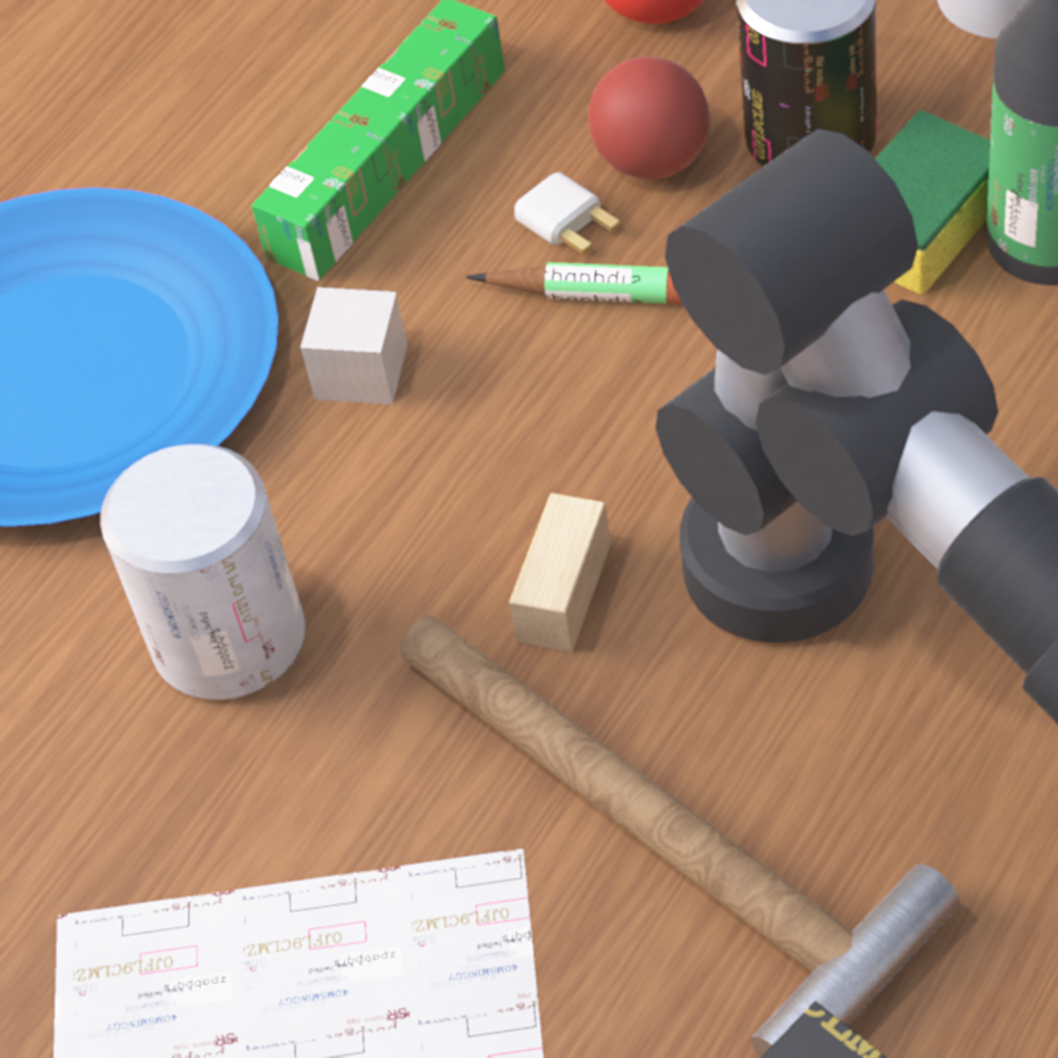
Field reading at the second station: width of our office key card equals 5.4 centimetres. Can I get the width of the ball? 6.5 centimetres.
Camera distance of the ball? 140.6 centimetres.
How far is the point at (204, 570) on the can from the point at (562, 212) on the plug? 34.2 centimetres.
